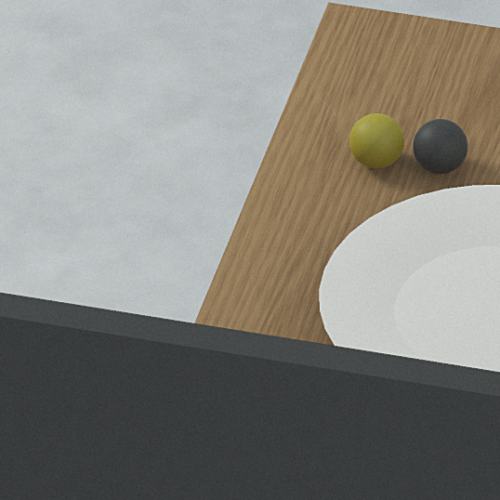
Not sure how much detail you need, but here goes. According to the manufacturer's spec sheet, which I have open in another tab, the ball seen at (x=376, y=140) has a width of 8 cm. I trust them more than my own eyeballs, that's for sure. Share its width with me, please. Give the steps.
Actual span ≈ 8.0 cm (as stated)
No estimate is needed, so the answer is 8.0 cm.
